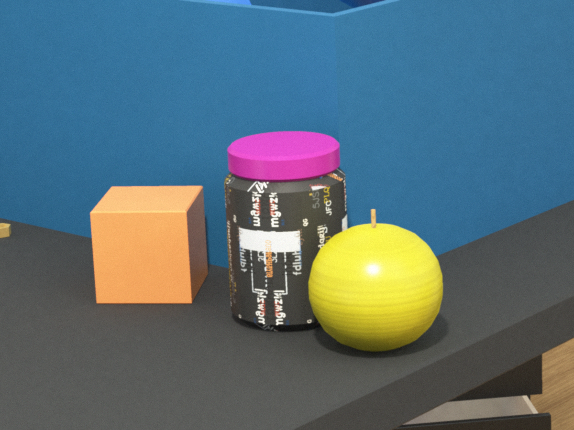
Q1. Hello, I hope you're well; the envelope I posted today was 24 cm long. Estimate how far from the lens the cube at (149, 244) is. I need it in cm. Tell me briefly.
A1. Seen from the camera, the cube at (149, 244) lies at a depth of 119.1 cm.

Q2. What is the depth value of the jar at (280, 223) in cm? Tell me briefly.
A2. Relative to the camera, the jar at (280, 223) sits at a depth of 111.9 cm.

